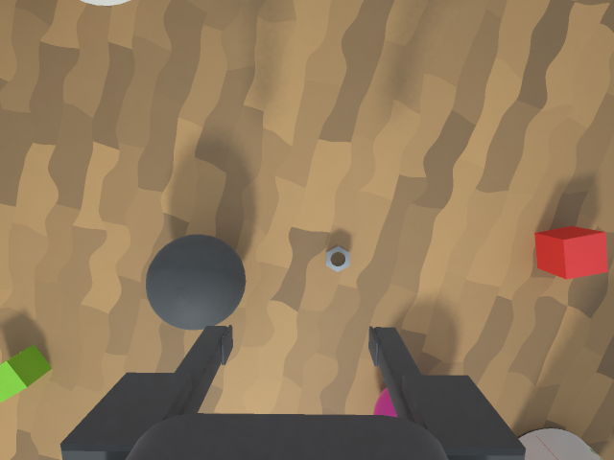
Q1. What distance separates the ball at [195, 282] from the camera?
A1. Close to 17.7 cm.

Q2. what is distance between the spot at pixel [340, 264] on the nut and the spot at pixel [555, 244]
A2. About 14.1 cm, straight-line.

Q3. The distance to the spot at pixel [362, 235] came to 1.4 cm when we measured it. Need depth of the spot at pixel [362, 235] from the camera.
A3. 1.4 cm can't be right. It looks like about 23.1 cm.

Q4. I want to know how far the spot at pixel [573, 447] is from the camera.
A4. 23.3 cm.

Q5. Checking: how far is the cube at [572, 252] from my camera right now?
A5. Approximately 20.6 cm.

